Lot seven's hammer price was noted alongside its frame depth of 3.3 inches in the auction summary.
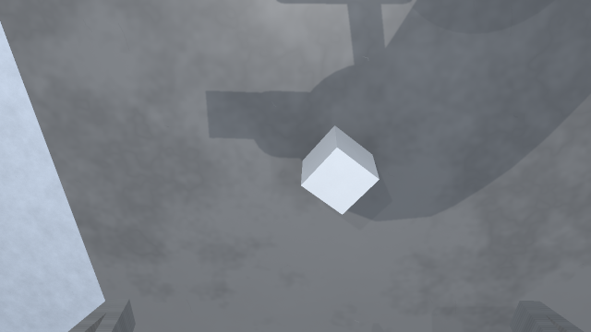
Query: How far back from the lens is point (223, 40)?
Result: approx. 9.9 inches
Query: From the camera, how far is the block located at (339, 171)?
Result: approx. 9.9 inches
